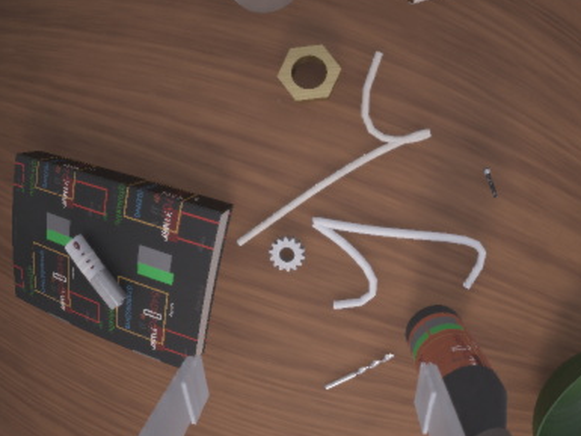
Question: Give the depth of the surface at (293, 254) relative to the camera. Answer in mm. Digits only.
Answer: 285

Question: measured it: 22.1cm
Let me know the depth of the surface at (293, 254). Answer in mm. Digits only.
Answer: 221

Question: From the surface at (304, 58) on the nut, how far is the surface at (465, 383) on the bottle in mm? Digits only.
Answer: 187

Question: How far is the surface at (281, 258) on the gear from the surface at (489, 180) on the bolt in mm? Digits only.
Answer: 137

